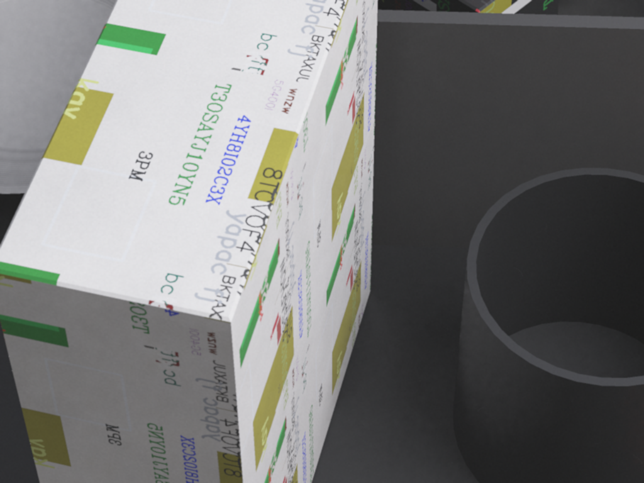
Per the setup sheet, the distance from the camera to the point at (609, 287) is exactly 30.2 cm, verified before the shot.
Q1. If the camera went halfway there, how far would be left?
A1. It works out to 15.1 cm.

